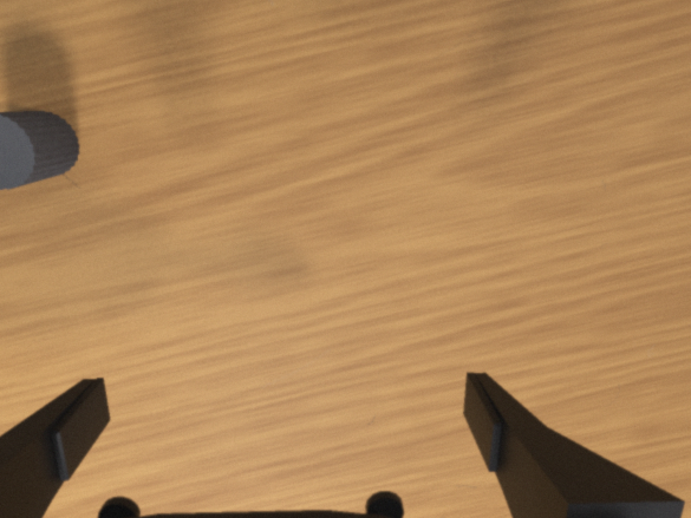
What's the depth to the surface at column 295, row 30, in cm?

15.8 cm

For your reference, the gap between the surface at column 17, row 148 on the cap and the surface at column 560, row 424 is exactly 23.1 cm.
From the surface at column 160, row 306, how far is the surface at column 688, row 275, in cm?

21.1 cm

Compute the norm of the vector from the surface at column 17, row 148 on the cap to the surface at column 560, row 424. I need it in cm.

23.1 cm

